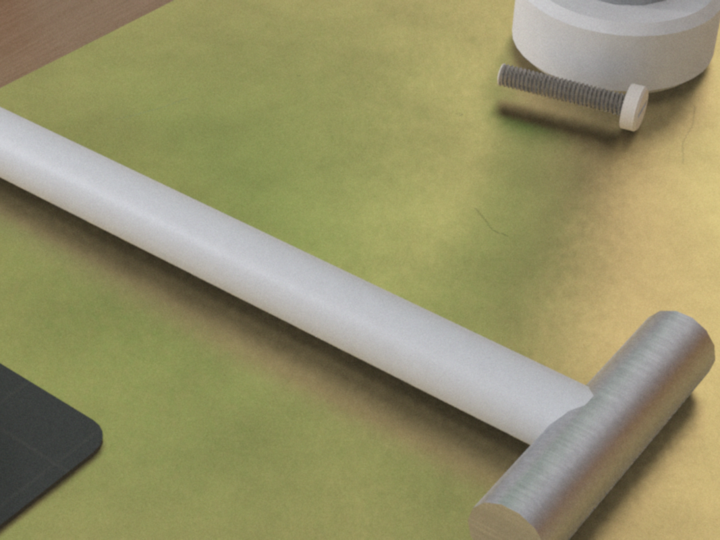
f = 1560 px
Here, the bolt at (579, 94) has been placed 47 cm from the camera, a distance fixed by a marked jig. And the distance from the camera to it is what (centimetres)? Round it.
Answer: 47 cm
